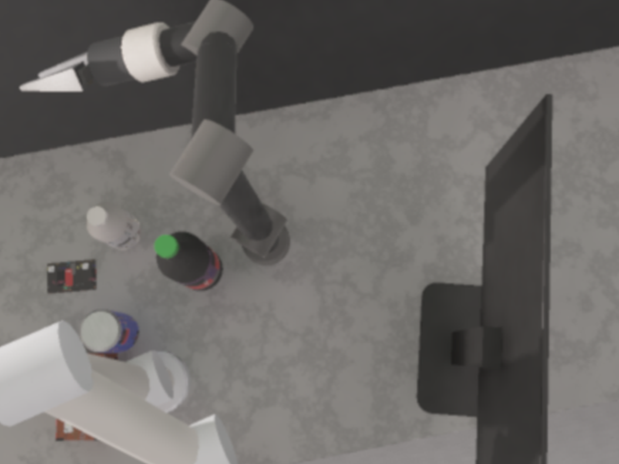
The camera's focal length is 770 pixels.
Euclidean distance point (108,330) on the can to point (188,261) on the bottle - 20 centimetres.
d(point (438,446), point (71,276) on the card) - 104 centimetres.
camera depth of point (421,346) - 131 centimetres.
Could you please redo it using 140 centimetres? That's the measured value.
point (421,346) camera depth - 140 centimetres.
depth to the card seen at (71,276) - 145 centimetres.
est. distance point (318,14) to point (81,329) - 77 centimetres.
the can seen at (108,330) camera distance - 130 centimetres.
